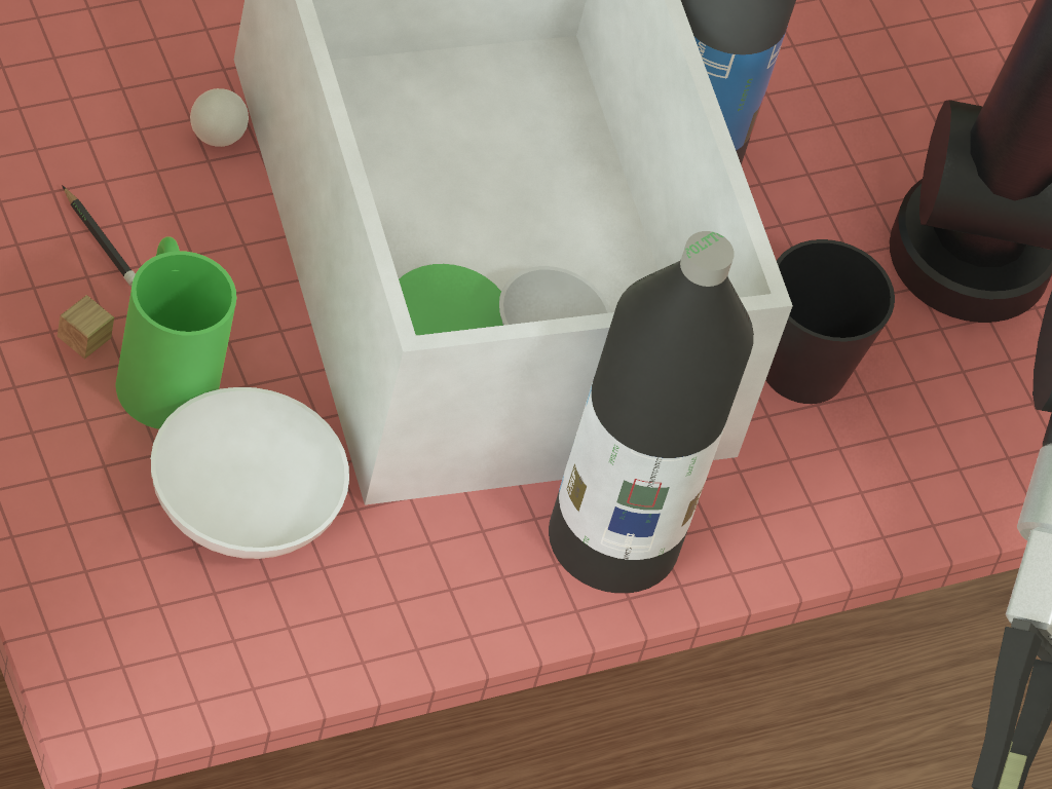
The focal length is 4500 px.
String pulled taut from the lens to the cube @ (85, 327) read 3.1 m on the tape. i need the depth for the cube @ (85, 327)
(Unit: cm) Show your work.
Distance = 310.0 cm, as given
So the depth is 310.0 cm.
